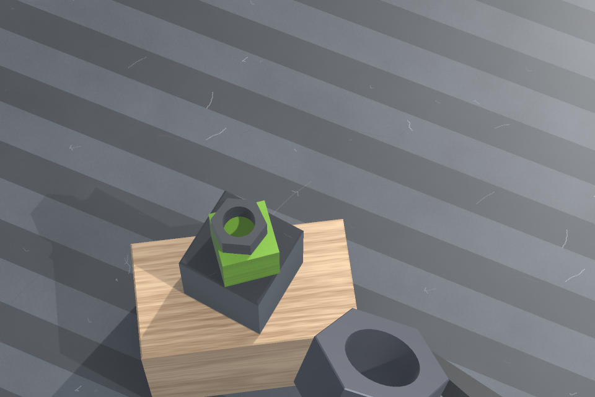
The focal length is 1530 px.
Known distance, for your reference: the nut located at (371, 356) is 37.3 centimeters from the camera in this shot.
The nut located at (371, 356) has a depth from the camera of 37.3 centimeters.
